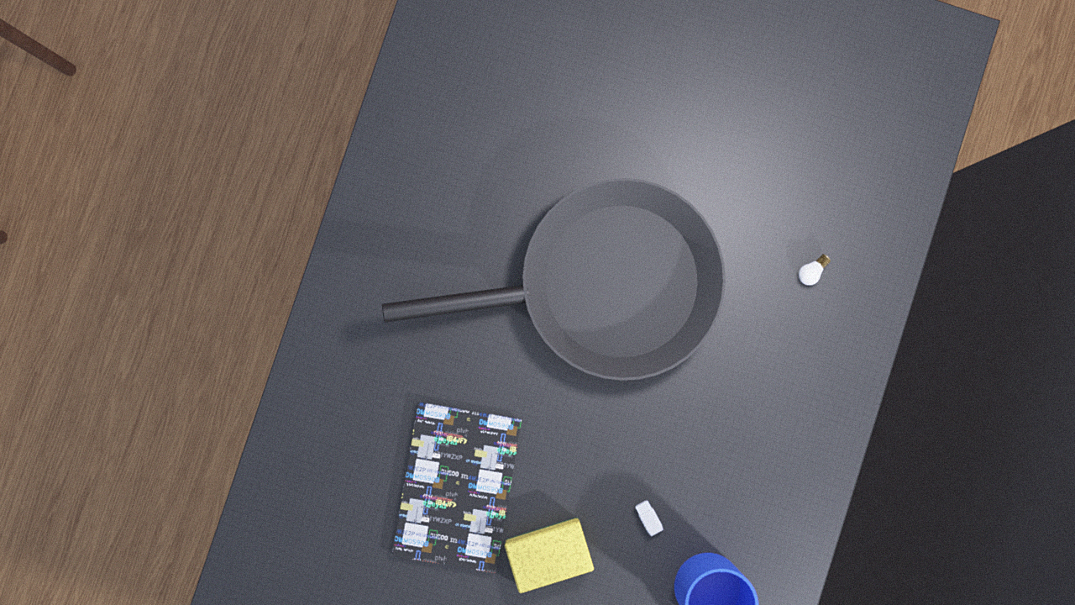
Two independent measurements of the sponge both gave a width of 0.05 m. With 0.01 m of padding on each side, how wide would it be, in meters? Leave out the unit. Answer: 0.07
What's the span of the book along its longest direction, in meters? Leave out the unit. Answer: 0.15
